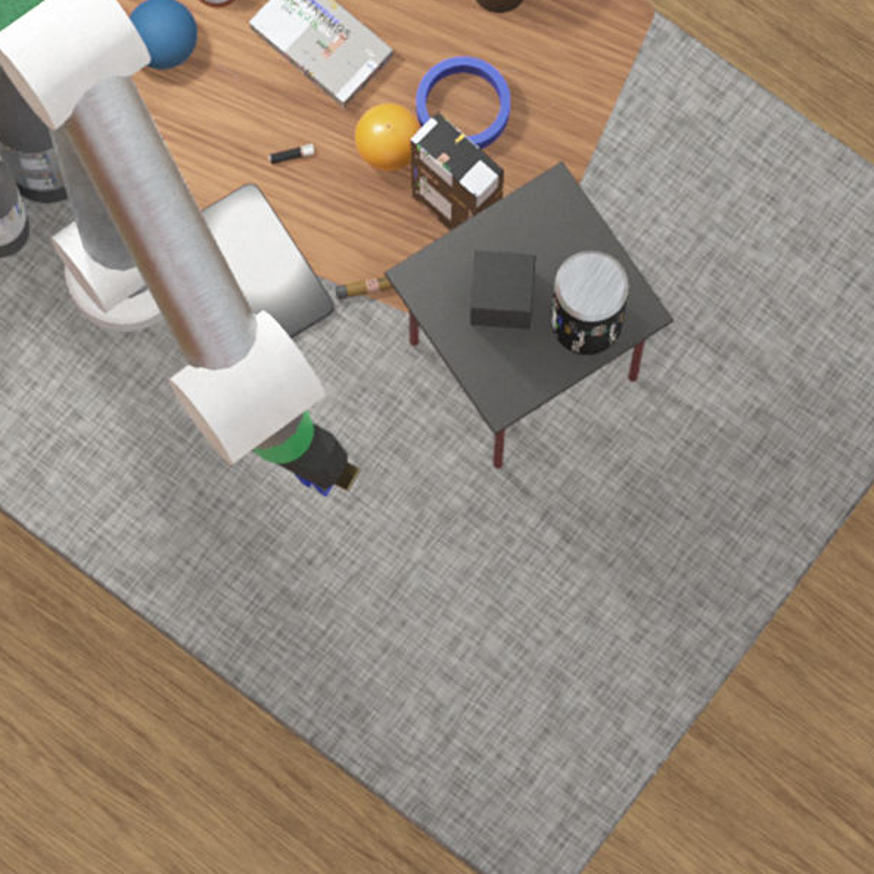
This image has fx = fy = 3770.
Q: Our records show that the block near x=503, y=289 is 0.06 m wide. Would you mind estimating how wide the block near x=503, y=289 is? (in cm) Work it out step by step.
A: True size = 6.0 cm (as stated)
So the width is 6.0 cm.
